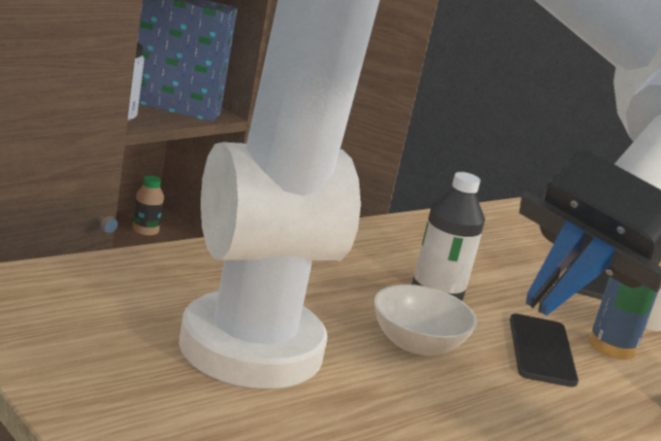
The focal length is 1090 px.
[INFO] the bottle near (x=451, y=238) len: 0.14 m
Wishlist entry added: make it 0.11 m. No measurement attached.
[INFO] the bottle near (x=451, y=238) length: 0.14 m
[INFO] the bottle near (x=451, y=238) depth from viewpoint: 1.27 m
